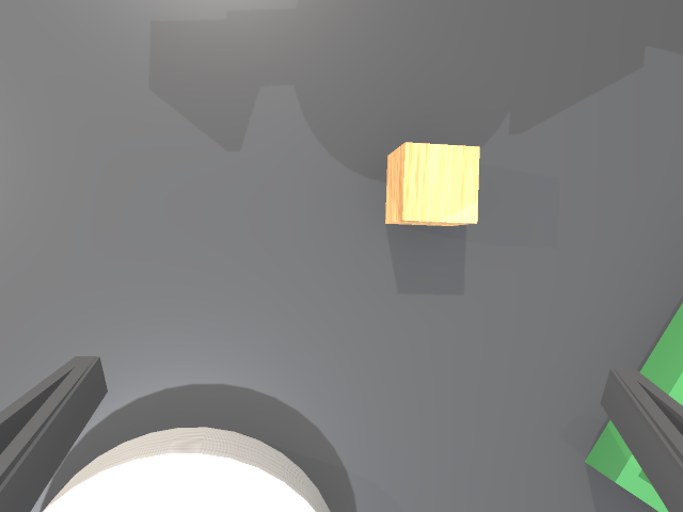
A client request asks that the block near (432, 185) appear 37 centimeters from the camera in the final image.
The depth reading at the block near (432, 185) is 17 centimeters.
